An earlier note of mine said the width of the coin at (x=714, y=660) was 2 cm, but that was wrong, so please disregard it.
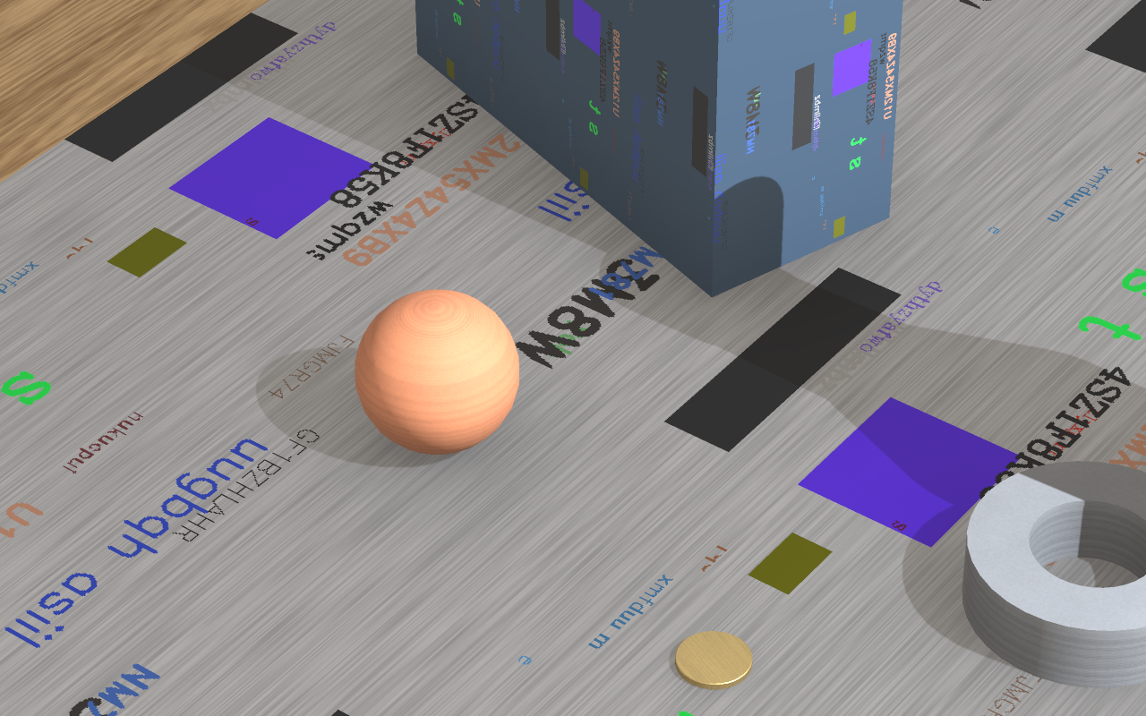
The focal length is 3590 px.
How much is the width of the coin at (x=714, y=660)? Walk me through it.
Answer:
Distance ≈ 87.3 cm
Edge pixels: (675, 660), (752, 660)
Apparent size = 752 - 675 = 77 px
Actual size = distance * apparent size / focal length = 87.3 * 77 / 3590 = 1.9 cm
